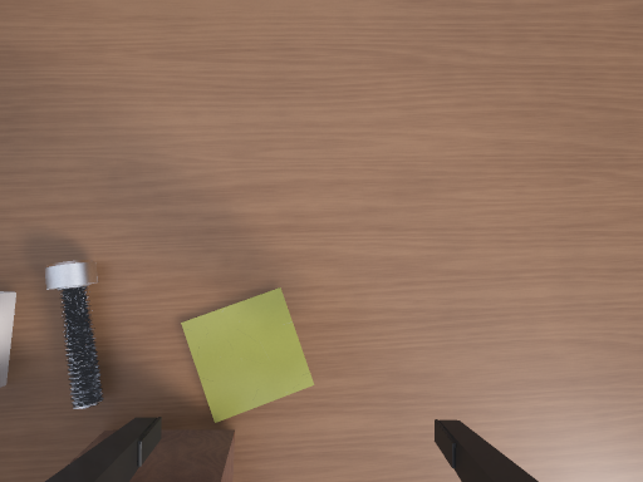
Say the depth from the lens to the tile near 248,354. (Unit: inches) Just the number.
7.6
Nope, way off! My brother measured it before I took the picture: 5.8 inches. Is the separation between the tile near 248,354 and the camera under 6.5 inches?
yes
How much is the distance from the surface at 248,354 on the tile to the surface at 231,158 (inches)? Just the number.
2.6
